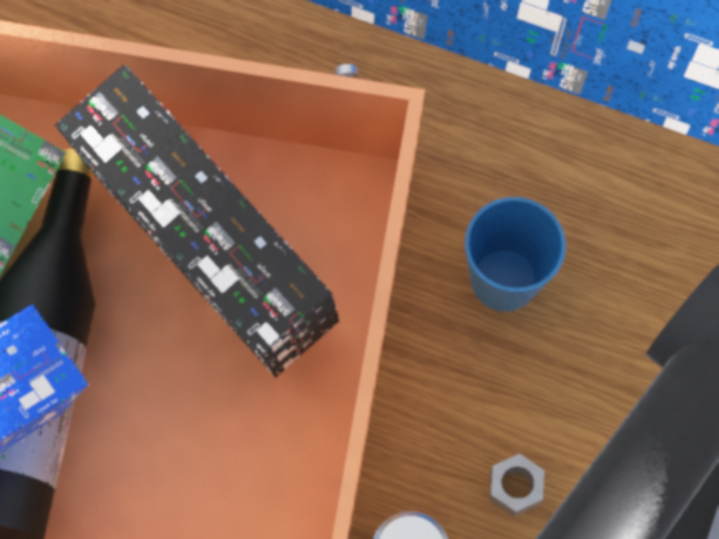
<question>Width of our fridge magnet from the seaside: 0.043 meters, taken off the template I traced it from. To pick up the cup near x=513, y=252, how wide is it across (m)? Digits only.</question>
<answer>0.08</answer>
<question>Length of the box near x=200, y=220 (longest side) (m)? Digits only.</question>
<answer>0.25</answer>
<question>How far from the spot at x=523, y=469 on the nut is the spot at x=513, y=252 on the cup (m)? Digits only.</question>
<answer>0.18</answer>
